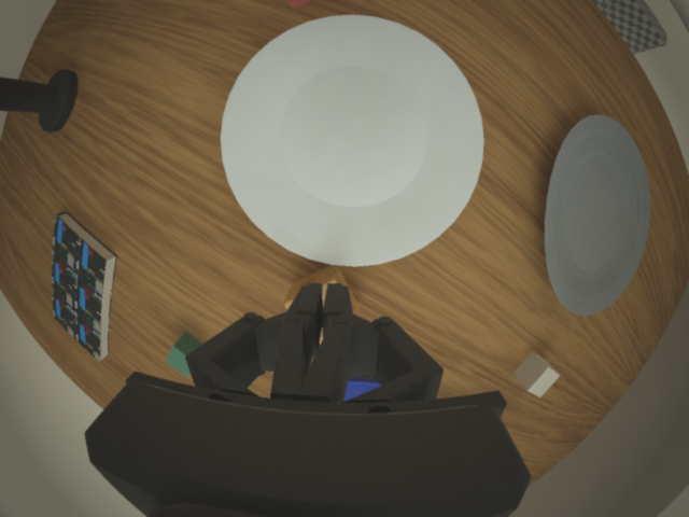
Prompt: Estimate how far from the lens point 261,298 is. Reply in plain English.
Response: The camera depth at point 261,298 is 25.4 centimeters.

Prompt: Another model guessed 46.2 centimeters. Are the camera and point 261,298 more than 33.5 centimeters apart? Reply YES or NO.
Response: NO

